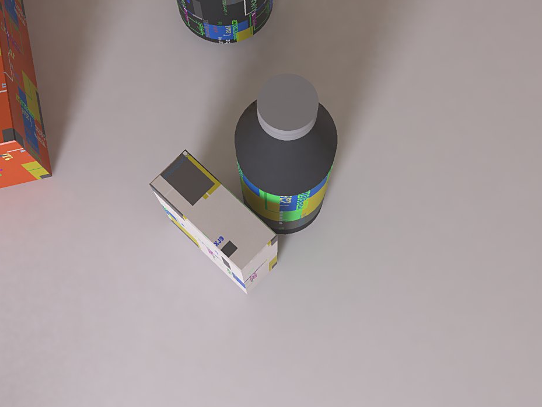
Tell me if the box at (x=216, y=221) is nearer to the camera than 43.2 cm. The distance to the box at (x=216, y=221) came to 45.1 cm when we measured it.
no
